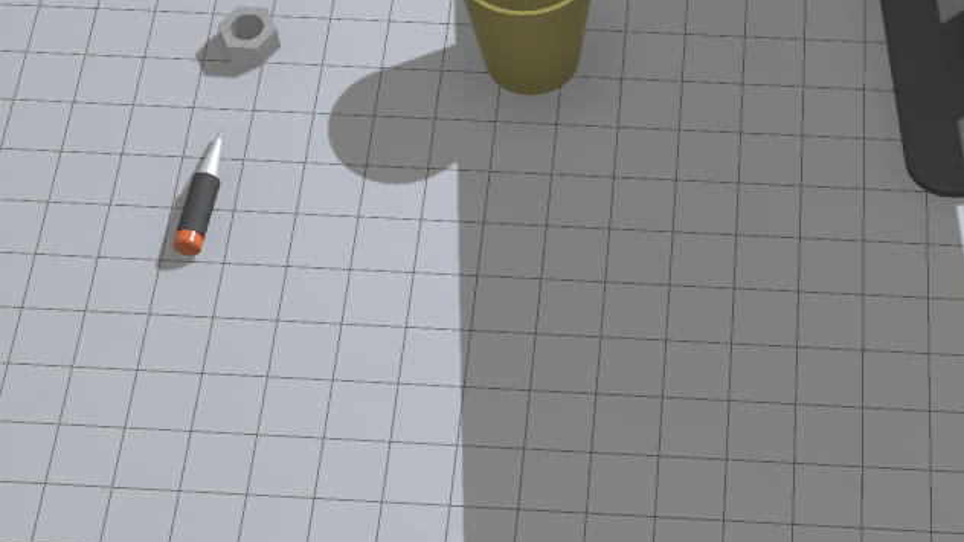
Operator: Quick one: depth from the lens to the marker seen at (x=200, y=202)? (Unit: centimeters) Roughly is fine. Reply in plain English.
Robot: The depth at the marker seen at (x=200, y=202) is 127 cm.
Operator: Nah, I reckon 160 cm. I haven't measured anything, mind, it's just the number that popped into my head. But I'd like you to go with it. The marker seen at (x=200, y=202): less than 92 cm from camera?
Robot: No.
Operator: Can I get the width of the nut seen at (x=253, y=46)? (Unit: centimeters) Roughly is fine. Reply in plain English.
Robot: The true width of the nut seen at (x=253, y=46) is 3 cm.
